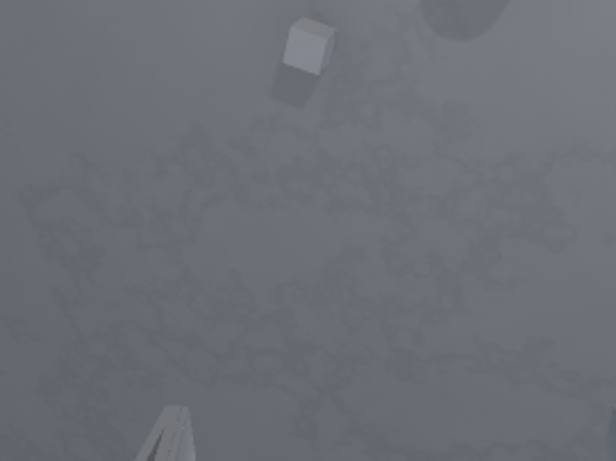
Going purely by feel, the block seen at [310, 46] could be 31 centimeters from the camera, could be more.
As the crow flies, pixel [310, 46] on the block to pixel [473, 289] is 17 centimeters.
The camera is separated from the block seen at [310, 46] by 36 centimeters.
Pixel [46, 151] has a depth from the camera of 46 centimeters.
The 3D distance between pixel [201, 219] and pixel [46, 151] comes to 11 centimeters.
